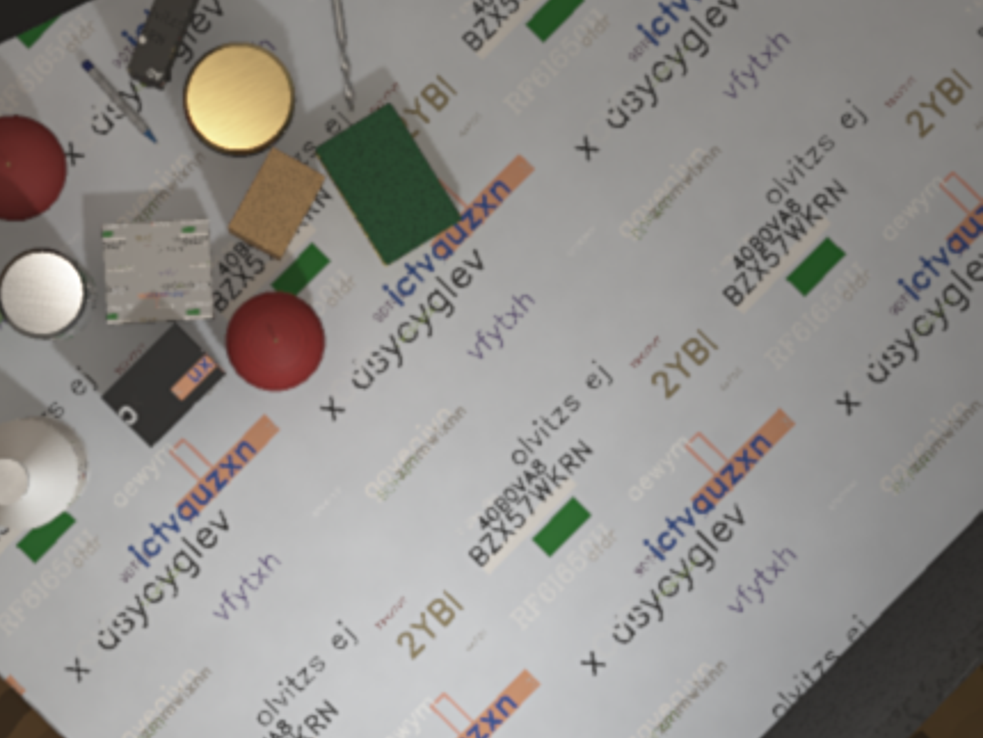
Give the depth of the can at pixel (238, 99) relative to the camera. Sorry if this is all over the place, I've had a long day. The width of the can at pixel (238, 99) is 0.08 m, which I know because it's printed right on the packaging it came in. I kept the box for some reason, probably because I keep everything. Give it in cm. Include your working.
True span ≈ 8.0 cm (as stated)
Endpoints: (184, 99), (293, 99)
Span in pixels = 293 - 184 = 109 px
Focal length ≈ 2690 px
Distance = focal length * true span / span in pixels = 2690 * 8.0 / 109 = 197.4 cm
